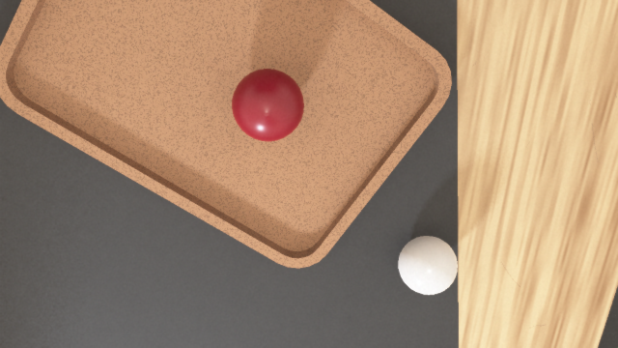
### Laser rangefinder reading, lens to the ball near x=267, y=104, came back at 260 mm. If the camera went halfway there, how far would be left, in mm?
130

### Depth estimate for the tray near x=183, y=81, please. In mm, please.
293

